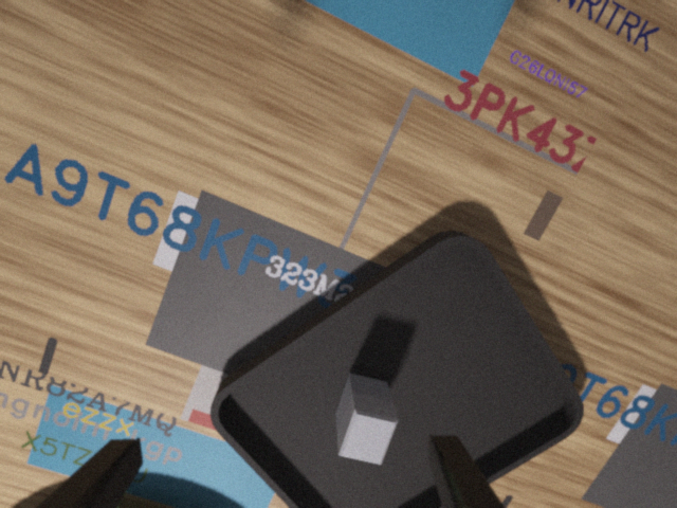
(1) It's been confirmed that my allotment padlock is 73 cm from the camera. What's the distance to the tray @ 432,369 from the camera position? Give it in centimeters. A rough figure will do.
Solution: Around 24 cm
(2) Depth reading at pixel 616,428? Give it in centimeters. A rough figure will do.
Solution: Around 26 cm
